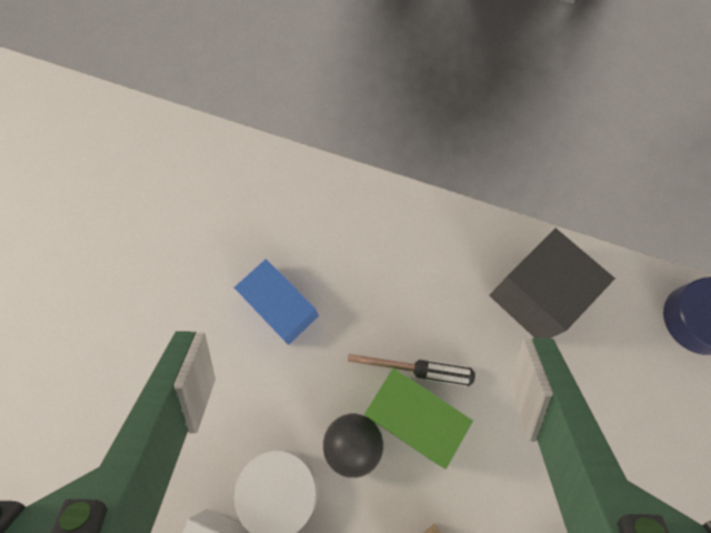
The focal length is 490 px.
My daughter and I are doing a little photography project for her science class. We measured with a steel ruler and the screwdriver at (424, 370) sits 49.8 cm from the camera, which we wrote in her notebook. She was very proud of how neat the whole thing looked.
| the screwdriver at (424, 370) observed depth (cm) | 49.8 |
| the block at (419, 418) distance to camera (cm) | 43.7 |
